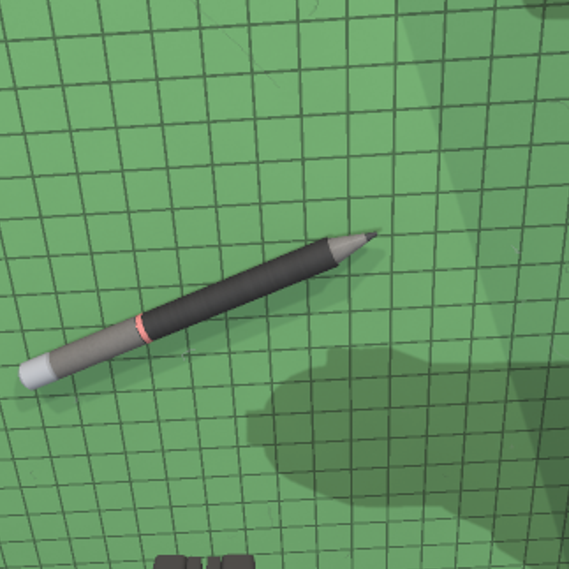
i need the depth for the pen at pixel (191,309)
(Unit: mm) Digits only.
216
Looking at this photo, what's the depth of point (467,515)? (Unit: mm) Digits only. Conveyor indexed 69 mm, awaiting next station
263
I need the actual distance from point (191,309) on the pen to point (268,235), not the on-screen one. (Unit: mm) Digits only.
26
